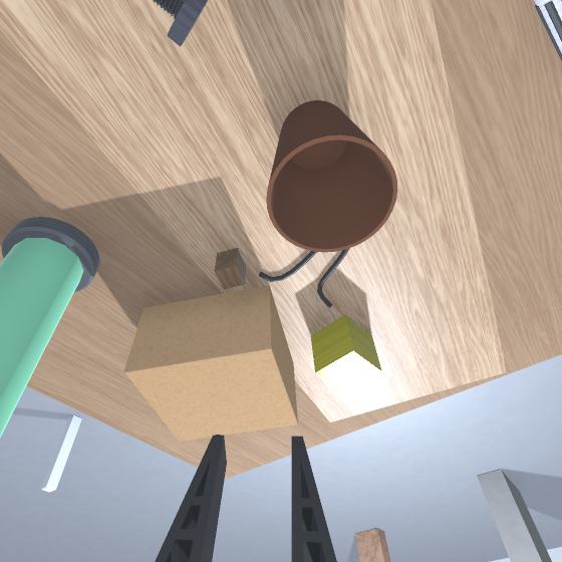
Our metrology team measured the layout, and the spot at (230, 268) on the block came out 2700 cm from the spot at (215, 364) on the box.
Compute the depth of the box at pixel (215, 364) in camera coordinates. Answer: 41.4 cm.
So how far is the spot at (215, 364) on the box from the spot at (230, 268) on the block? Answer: About 10.2 cm, going by the photo. Is 2700 cm a typo?
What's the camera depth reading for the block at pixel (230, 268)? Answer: 41.4 cm.
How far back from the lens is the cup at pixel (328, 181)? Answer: 35.7 cm.
